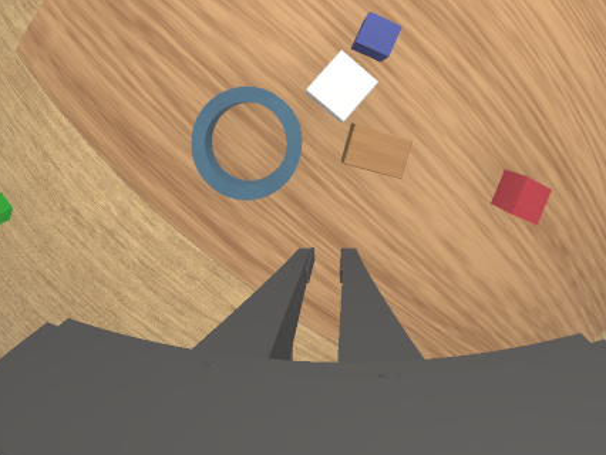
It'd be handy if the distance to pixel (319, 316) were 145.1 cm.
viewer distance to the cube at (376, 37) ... 23.5 cm
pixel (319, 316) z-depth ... 36.8 cm
